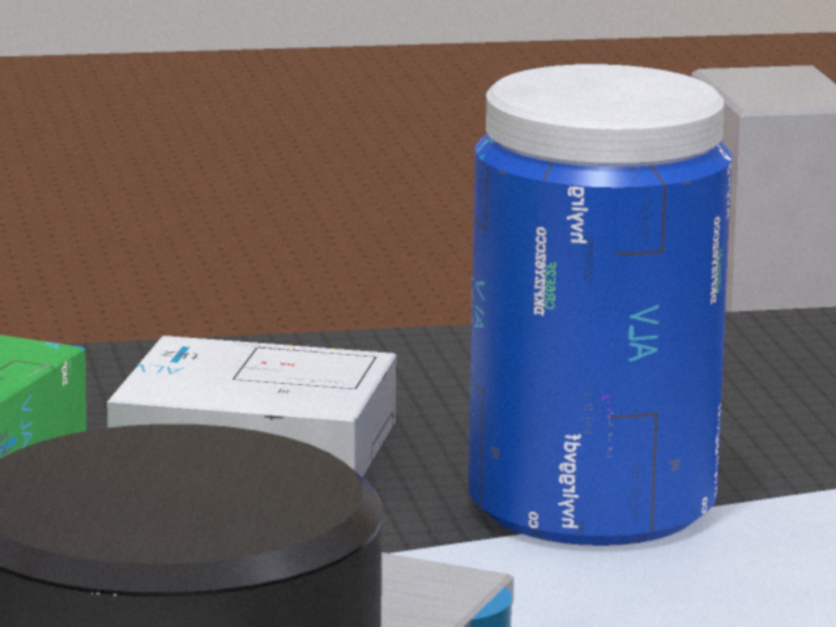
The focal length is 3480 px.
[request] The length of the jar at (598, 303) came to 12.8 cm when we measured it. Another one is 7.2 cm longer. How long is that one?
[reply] 20 cm
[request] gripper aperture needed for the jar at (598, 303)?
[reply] 6.6 cm
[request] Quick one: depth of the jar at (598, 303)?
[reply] 89.4 cm
